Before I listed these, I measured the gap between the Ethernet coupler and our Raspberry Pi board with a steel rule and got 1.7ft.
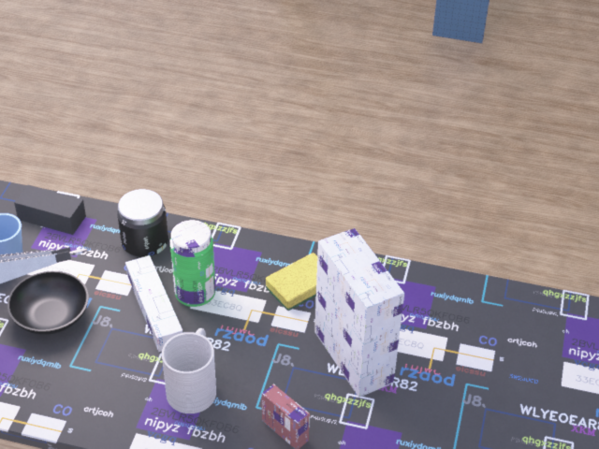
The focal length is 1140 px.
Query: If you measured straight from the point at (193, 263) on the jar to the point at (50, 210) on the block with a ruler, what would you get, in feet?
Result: As the crow flies, the point at (193, 263) on the jar to the point at (50, 210) on the block is 1.1ft.
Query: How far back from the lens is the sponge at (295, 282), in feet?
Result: The camera is separated from the sponge at (295, 282) by 6.5ft.
